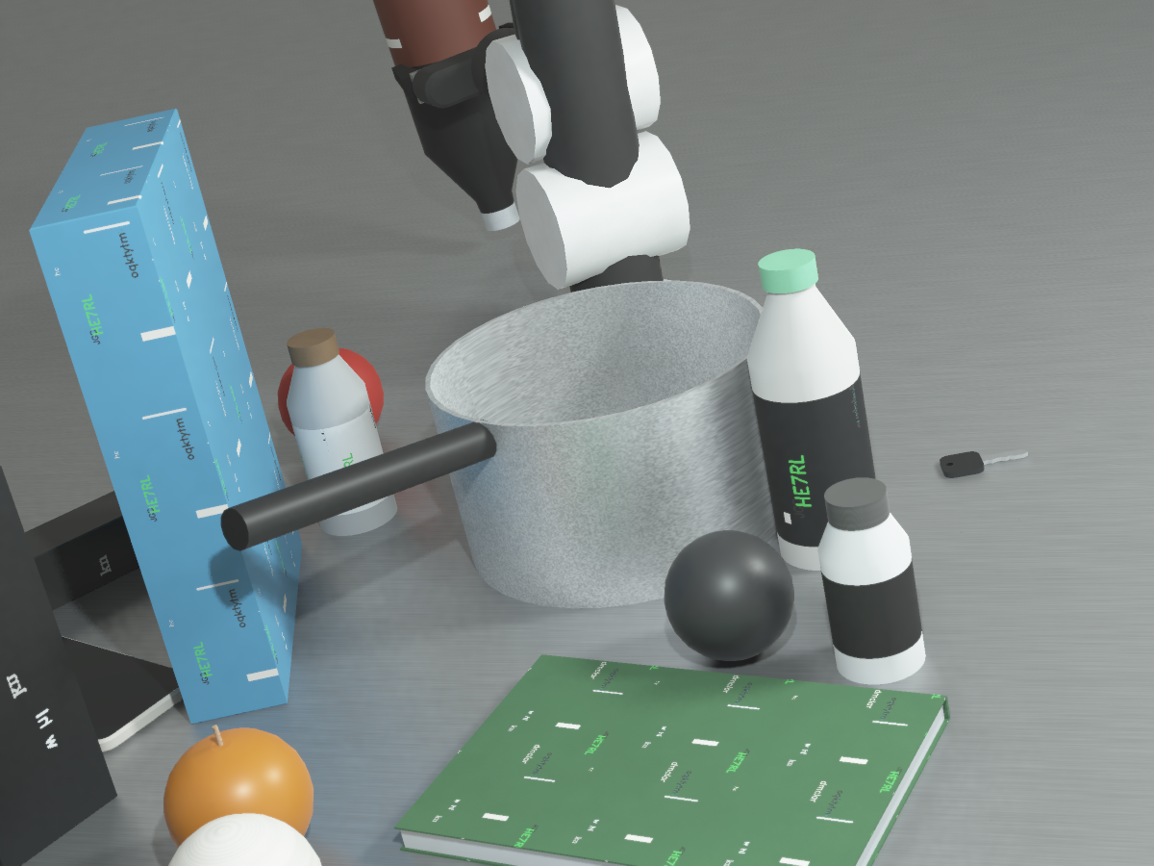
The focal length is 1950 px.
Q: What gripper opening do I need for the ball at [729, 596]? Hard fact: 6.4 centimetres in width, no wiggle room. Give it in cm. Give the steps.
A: Real size ≈ 6.4 cm, as given
So the width is 6.4 cm.
